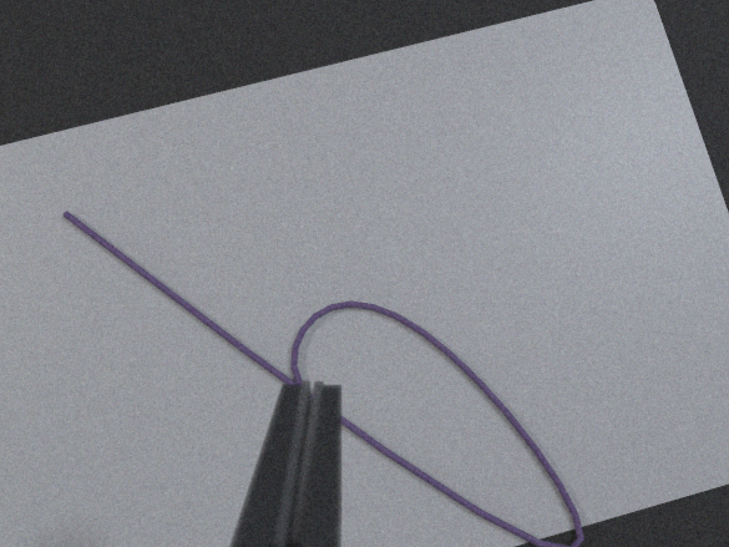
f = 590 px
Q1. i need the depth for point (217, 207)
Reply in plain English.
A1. It's about 11.5 in away.

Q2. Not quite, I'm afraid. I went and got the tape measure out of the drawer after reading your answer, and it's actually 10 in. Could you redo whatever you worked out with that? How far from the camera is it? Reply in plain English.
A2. The camera is 10 in from point (217, 207).

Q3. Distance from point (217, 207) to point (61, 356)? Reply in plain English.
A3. Straight line: 3.5 in.

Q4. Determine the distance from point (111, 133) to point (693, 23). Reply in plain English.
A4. It comes to 10.5 in.

